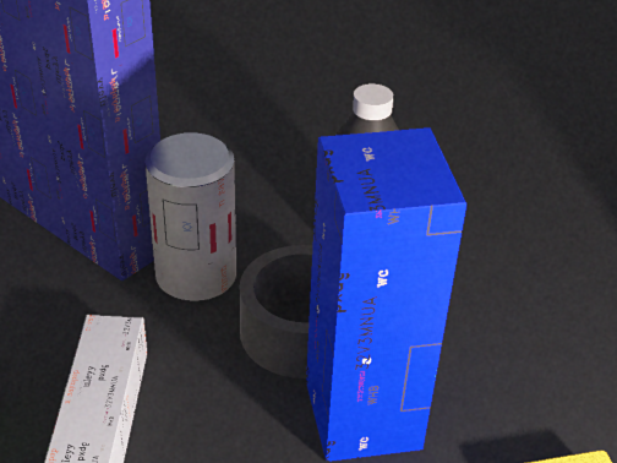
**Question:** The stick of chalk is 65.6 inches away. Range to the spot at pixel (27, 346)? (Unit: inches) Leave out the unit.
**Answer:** 30.8

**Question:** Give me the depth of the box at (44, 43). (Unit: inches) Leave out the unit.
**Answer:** 29.4

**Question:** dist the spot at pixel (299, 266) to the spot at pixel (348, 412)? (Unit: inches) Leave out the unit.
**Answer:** 6.5

